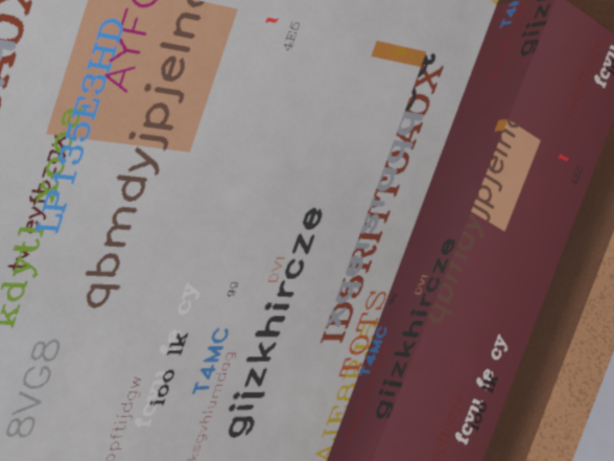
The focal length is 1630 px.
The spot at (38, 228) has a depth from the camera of 14.3 inches.
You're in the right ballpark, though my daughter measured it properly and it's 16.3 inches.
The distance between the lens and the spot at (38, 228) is 16.3 inches.
